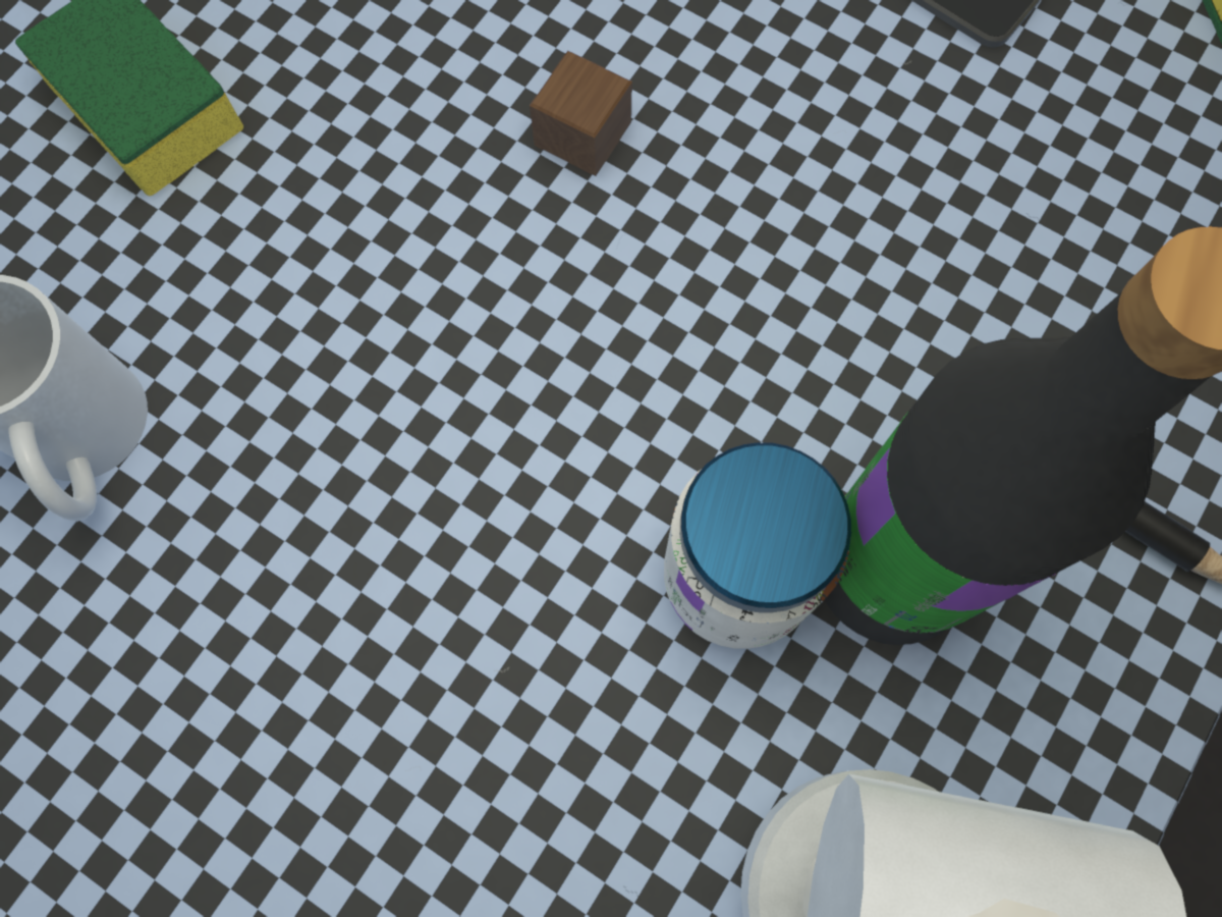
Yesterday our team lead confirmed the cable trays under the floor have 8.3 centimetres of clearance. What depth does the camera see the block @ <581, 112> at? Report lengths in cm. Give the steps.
True span: about 5.1 cm
Opposite edges: (540, 91), (624, 133)
Span in the image = sqrt((624 - 540)^2 + (133 - 91)^2) = 94 px
Focal length: about 1100 px
Depth = focal length * true span / span in the image = 1100 * 5.1 / 94 = 59.7 cm
